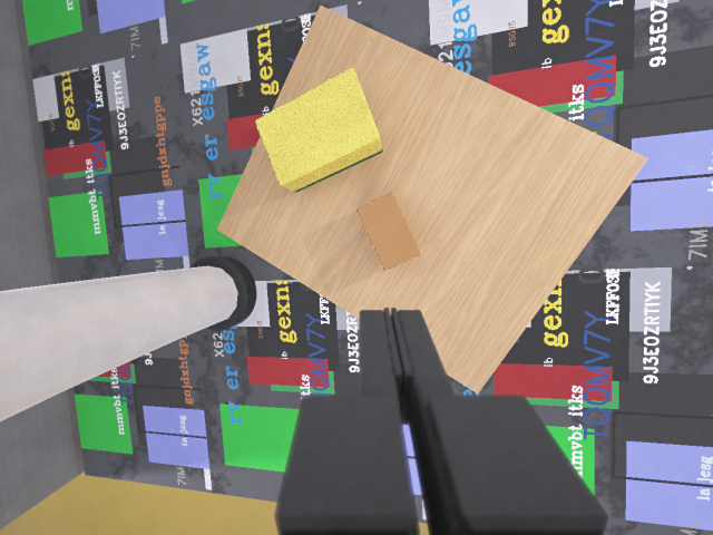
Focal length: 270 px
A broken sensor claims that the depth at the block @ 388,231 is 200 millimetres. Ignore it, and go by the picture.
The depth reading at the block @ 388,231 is 260 millimetres.
